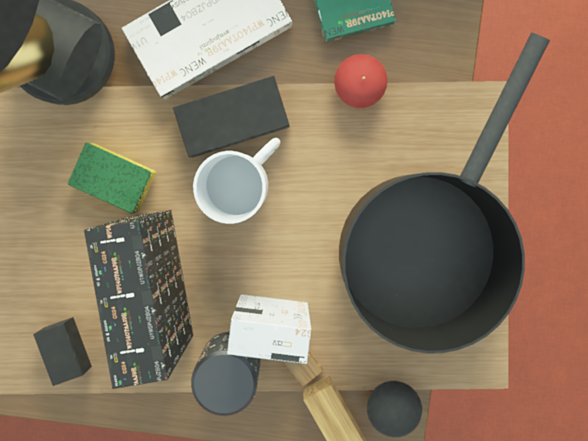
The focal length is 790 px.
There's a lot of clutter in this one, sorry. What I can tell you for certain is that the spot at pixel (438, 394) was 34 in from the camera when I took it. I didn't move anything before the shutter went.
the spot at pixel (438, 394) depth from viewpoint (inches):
34
